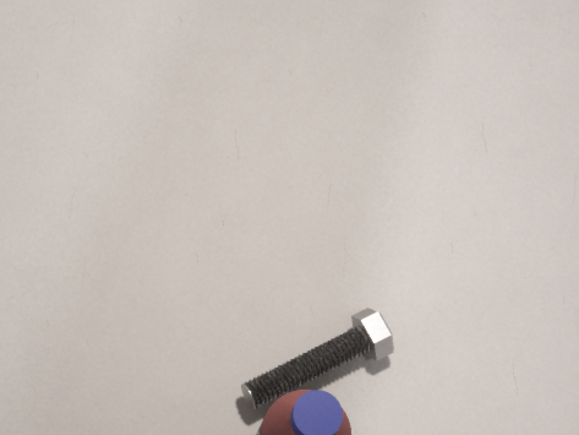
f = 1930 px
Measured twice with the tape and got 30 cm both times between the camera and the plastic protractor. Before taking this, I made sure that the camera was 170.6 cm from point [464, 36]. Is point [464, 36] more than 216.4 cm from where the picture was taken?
No
